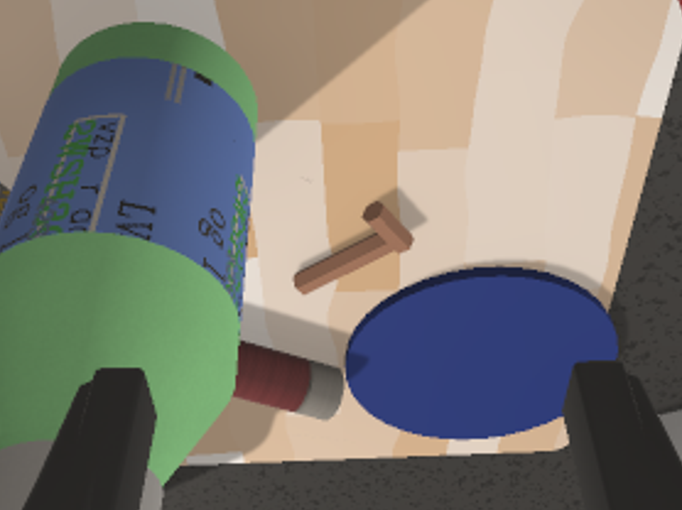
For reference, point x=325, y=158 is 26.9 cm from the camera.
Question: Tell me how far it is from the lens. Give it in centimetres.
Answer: 26.9 cm.

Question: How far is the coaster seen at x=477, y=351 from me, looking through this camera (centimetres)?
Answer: 33.7 cm.

